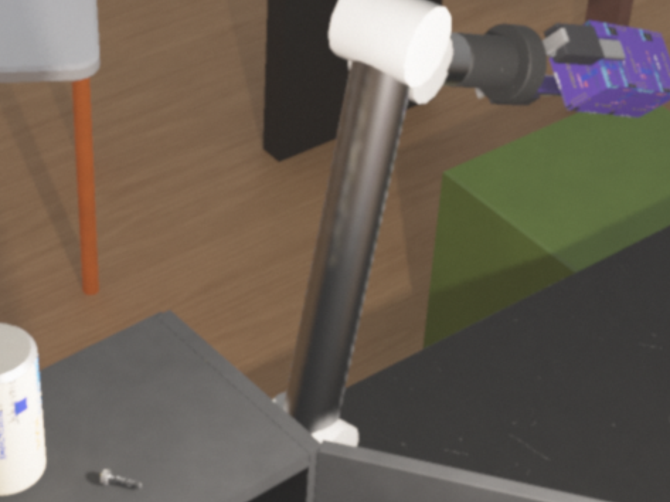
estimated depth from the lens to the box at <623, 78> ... 1.83 meters.
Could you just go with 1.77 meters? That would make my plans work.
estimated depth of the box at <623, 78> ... 1.83 meters.
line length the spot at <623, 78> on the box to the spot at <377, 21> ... 0.5 meters.
